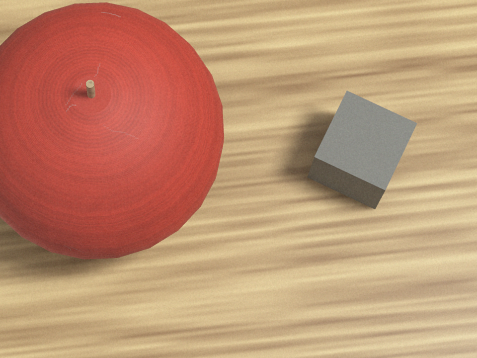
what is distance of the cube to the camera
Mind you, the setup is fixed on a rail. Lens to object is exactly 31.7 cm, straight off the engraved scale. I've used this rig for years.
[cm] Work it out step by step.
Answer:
Depth ≈ 31.7 cm (from the question)
No estimate is needed, so the answer is 31.7 cm.
